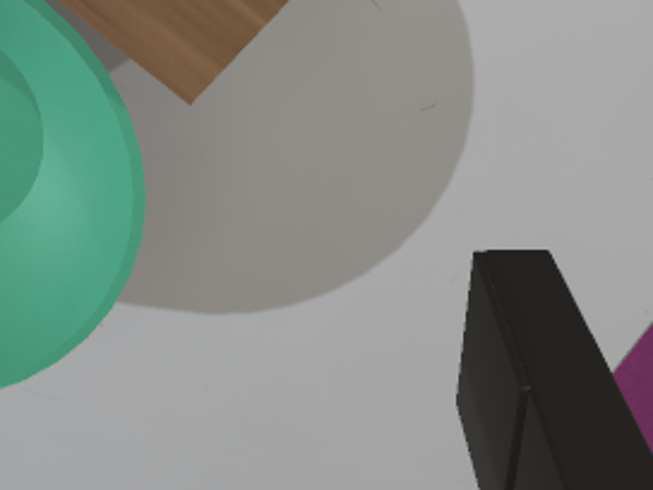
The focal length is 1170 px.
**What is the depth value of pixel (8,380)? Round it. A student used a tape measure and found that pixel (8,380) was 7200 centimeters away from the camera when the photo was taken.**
Roughly 30 centimeters. The 7200 centimeters figure must have the wrong number or unit.

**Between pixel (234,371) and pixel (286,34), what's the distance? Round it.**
About 11 centimeters

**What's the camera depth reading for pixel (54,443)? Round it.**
About 36 centimeters

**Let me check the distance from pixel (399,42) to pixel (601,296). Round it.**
About 10 centimeters

